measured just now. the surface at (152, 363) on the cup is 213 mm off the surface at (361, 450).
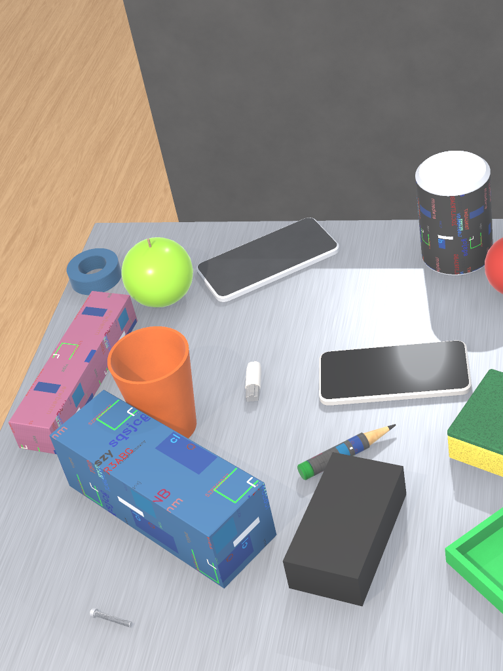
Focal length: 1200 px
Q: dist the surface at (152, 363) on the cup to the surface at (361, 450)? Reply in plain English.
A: According to the information above, 213 mm.
